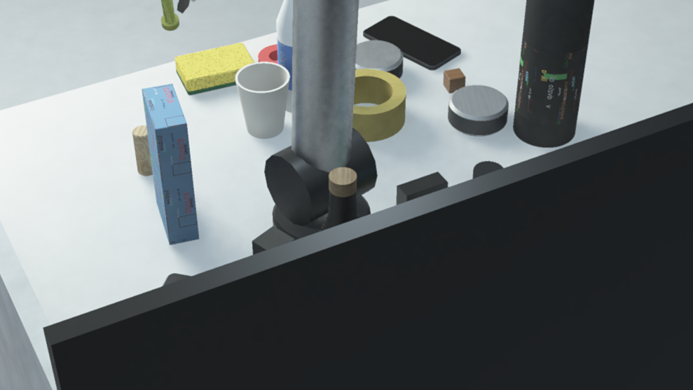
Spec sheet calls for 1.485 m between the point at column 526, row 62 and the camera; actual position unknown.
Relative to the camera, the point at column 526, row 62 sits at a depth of 1.686 m.
